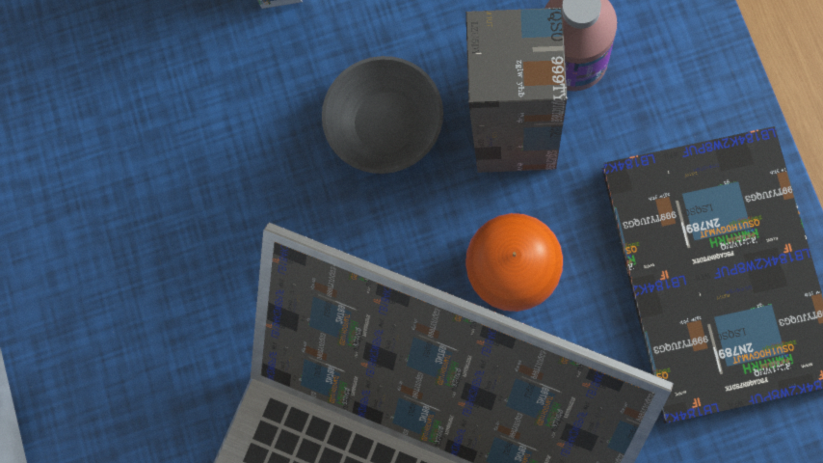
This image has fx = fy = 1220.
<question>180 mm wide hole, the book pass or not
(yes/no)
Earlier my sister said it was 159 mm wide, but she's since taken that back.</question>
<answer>Yes</answer>
